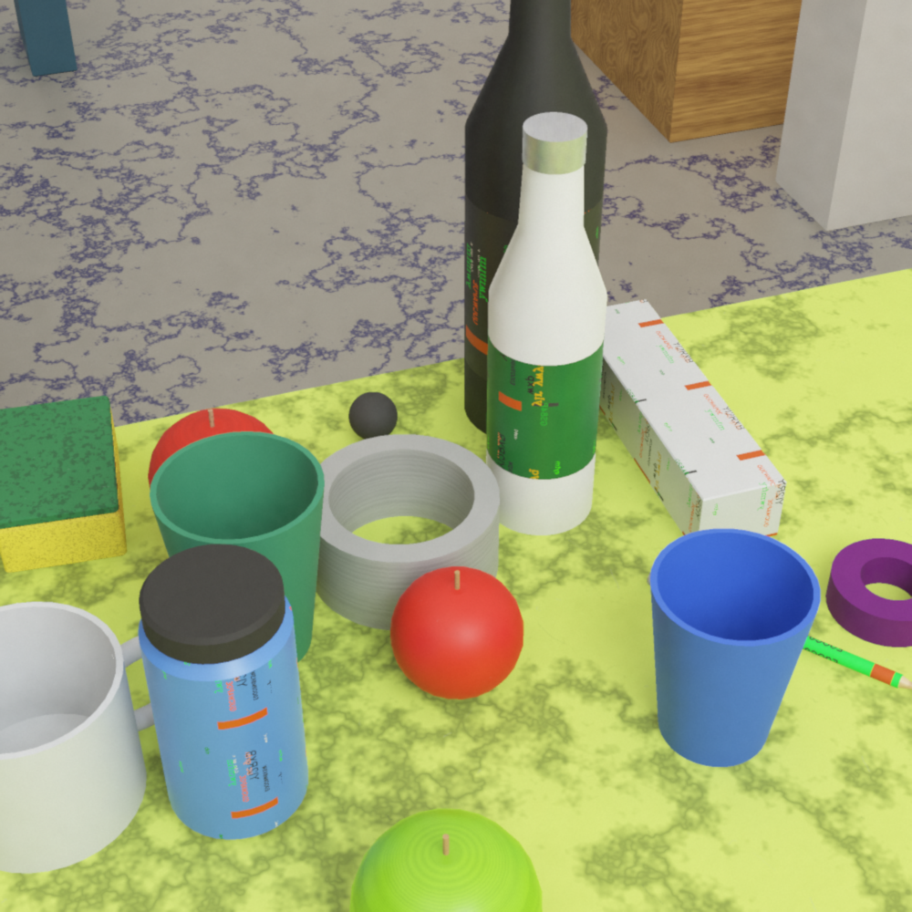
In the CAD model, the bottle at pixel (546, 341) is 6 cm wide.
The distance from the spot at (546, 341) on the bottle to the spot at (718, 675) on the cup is 20 cm.
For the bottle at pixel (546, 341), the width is 6 cm.
